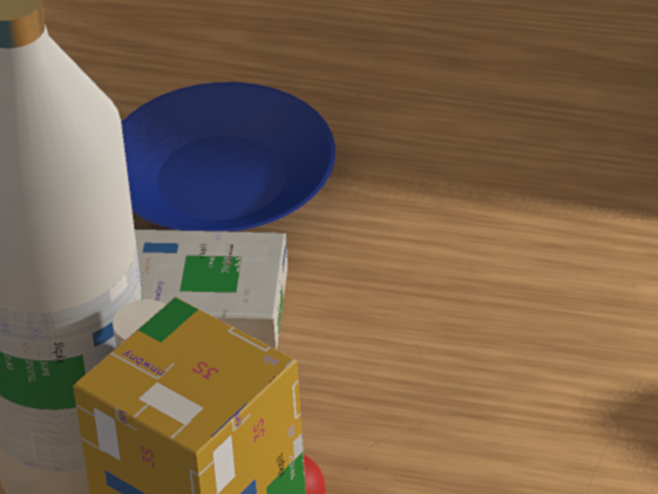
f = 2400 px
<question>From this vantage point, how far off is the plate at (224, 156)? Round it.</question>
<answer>149 centimetres</answer>
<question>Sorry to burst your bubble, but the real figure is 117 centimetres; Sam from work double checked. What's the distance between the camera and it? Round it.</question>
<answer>117 centimetres</answer>
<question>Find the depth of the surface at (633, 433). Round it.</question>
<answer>103 centimetres</answer>
